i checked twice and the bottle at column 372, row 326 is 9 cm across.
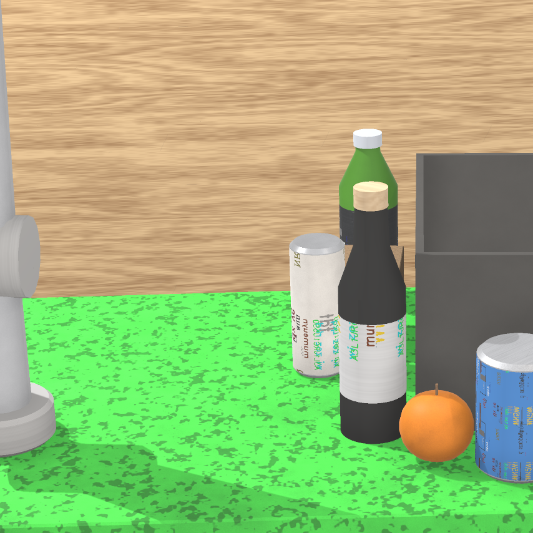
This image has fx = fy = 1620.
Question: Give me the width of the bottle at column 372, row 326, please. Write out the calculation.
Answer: Physical span ~ 9.0 cm (as stated)
Answer: 9.0 cm
